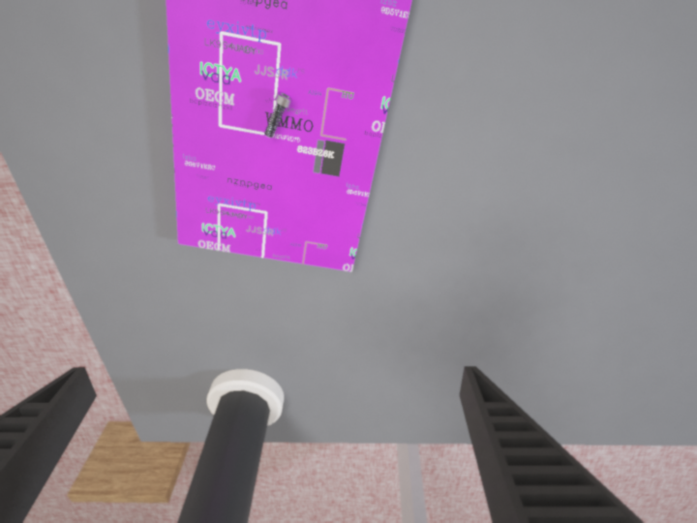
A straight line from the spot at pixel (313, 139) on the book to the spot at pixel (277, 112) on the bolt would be 3.6 centimeters long.
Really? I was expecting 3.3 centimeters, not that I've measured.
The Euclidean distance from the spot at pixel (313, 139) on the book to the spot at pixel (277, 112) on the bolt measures 3.6 centimeters.
